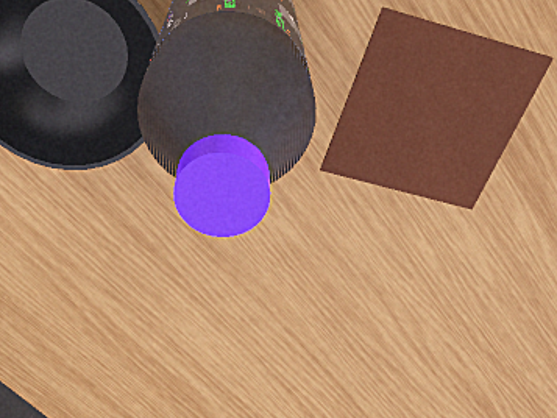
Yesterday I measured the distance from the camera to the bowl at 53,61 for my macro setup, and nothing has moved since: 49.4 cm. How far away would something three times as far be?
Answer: That would be 148.2 cm.
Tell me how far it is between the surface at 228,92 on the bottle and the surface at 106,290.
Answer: 36.6 cm
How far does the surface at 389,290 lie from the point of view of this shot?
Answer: The depth is 61.9 cm.
